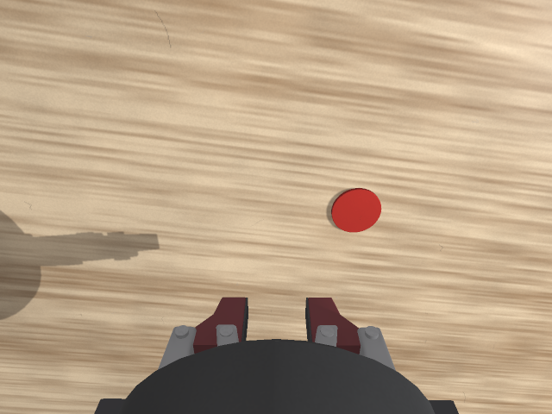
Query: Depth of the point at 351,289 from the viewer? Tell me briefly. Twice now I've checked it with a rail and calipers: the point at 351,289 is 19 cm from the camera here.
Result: 19 cm, going by the figure you gave.
